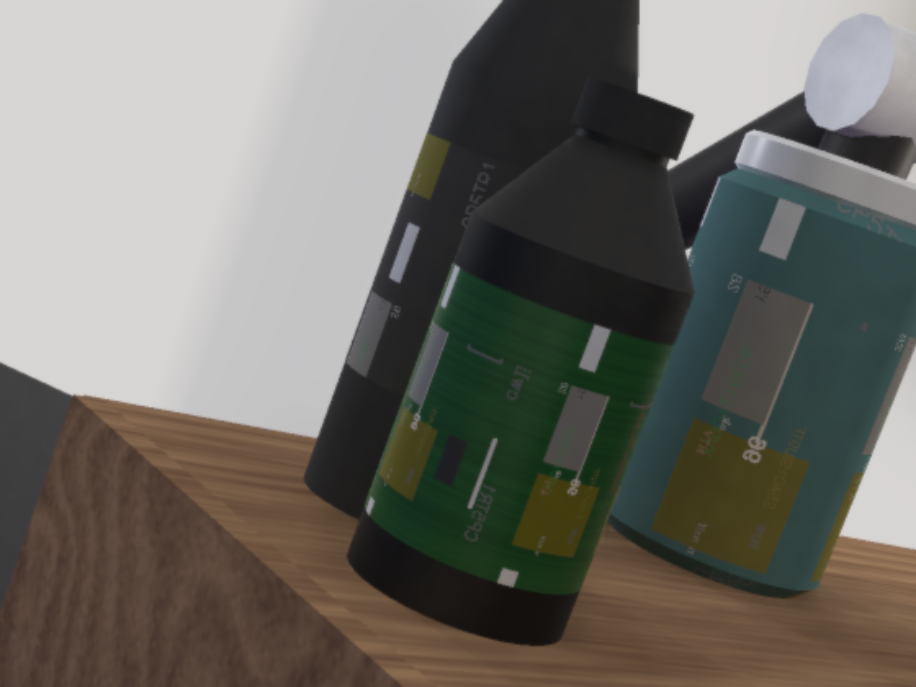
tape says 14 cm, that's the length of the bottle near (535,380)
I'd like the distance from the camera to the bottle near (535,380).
41.3 cm from the camera.

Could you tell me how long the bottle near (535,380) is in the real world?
14 cm.

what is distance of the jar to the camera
Depth: 55.6 cm.

